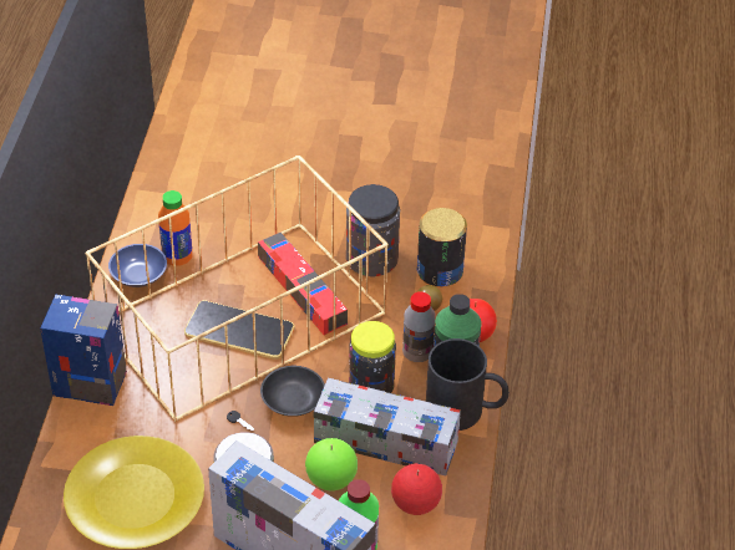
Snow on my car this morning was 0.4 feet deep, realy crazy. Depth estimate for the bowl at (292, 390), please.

Measured from the camera, the bowl at (292, 390) is 8.1 feet away.

